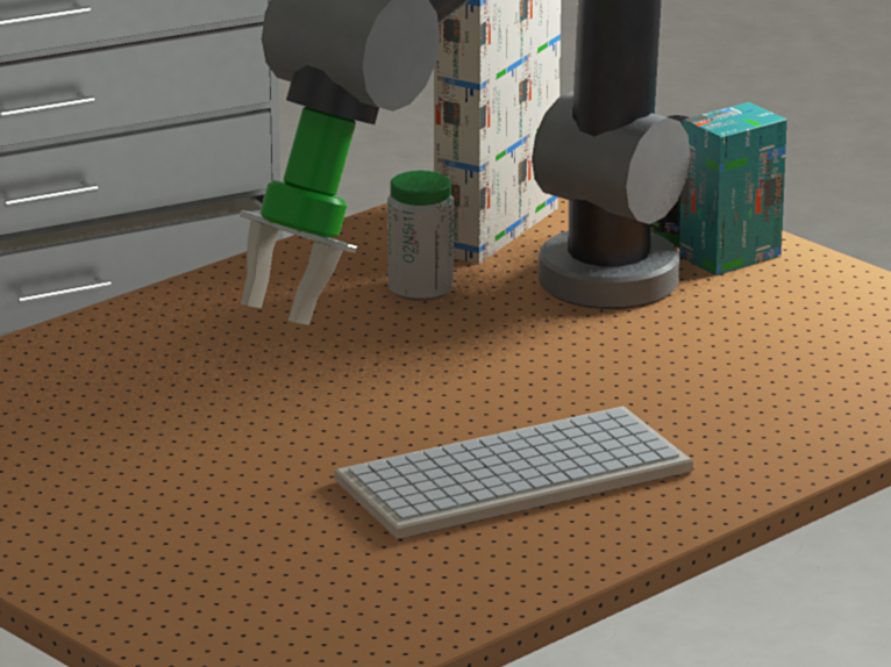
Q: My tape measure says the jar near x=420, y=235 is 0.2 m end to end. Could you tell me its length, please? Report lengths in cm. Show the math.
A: True span = 20.0 cm (your figure)
No estimate is needed, so the answer is 20.0 cm.
